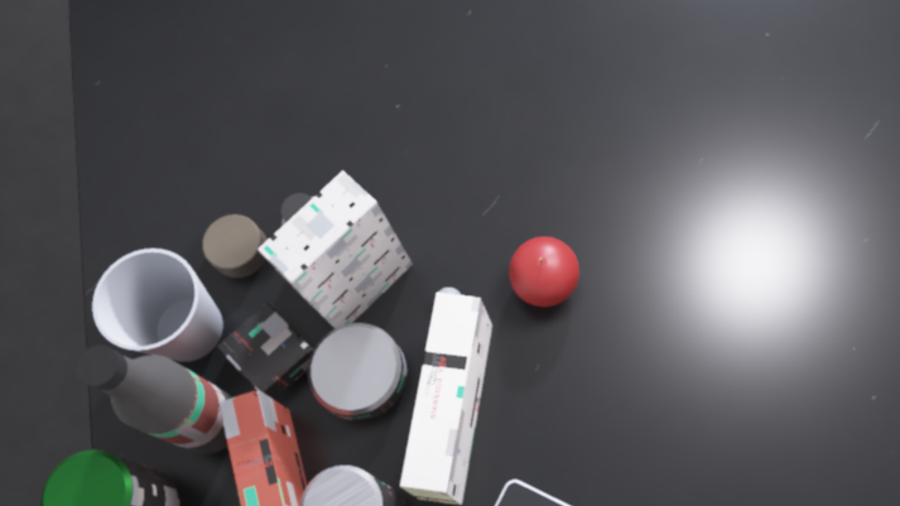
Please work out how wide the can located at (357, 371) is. Maybe 0.089m.
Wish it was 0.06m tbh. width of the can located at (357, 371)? I'd put it at 0.089m.
